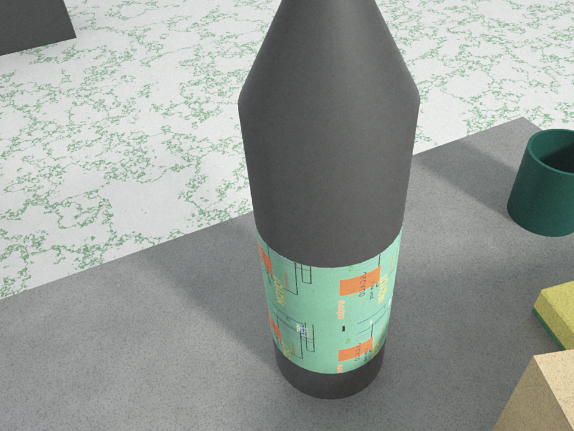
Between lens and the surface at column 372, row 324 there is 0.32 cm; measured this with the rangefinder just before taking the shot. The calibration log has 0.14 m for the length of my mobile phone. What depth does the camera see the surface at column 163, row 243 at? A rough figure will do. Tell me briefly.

I'd estimate 0.5 m.

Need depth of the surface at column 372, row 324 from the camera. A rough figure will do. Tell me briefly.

Roughly 0.32 m. The 0.32 cm figure must have the wrong number or unit.

